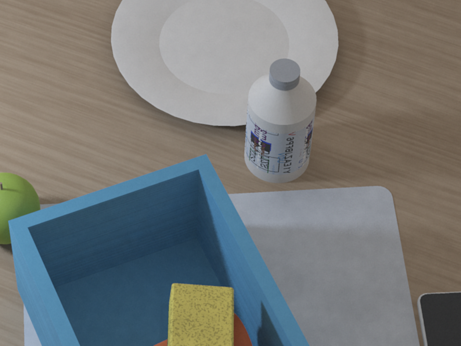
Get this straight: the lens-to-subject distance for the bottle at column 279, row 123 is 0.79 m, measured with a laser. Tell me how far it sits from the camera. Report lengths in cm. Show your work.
Distance = 79.0 cm (your figure)
There's nothing to calculate: the depth is 79.0 cm.
